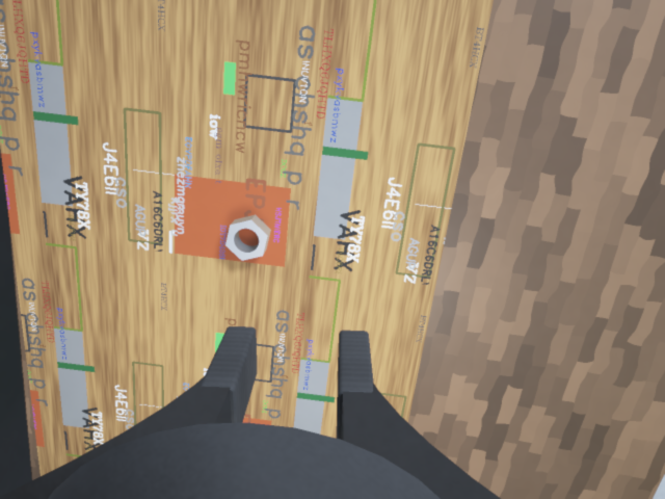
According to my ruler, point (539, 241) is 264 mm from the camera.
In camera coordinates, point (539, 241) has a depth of 264 mm.
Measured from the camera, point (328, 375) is 299 mm away.
